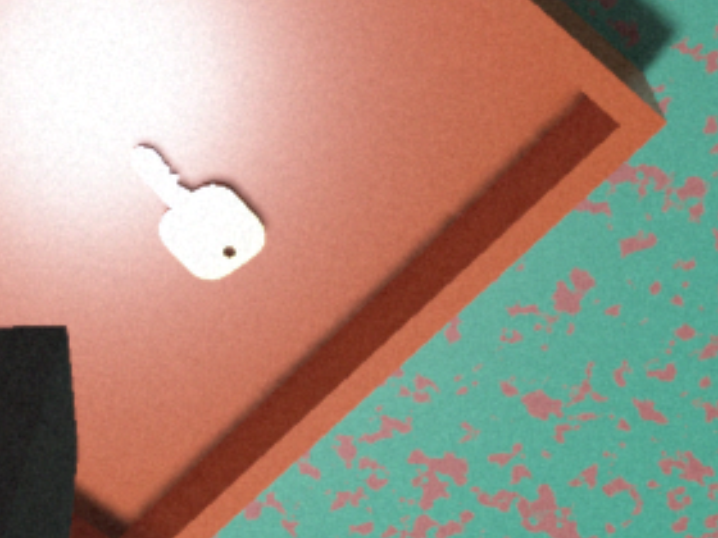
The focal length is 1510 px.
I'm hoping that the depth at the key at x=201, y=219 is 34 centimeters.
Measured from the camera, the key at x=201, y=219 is 41 centimeters away.
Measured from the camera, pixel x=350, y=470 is 45 centimeters away.
